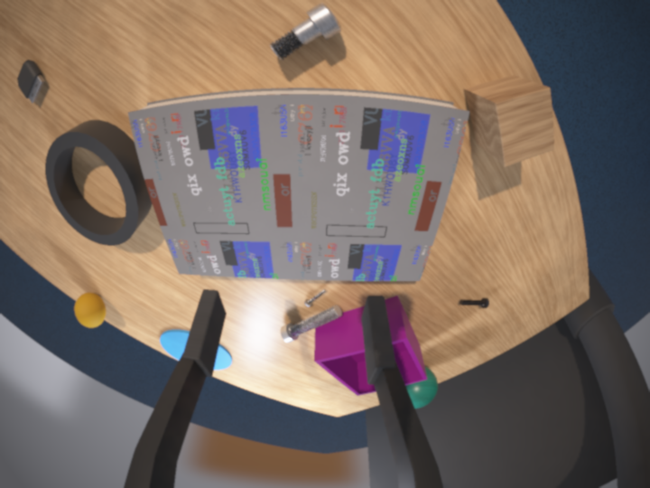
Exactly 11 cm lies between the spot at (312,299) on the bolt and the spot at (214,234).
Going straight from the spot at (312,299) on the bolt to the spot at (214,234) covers 11 cm.
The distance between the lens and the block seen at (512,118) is 11.2 cm.
